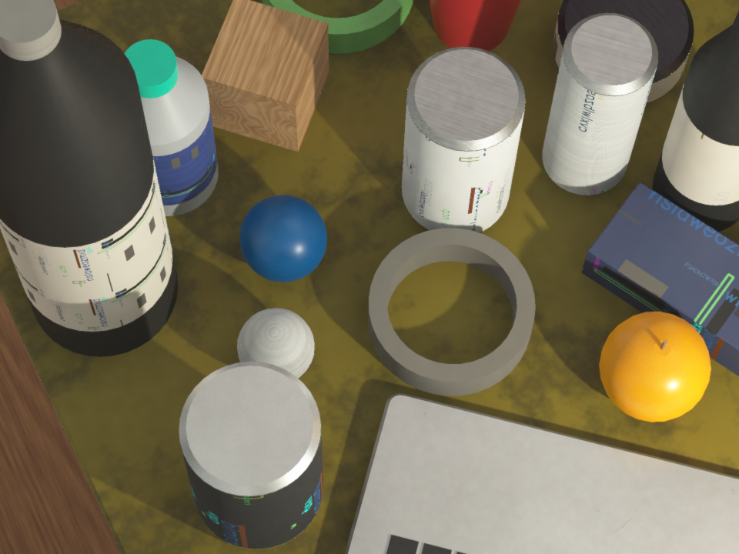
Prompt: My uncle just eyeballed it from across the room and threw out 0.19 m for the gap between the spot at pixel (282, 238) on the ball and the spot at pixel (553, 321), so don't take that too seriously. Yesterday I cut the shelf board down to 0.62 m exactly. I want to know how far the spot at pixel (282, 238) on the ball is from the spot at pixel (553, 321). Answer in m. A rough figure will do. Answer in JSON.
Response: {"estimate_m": 0.17}

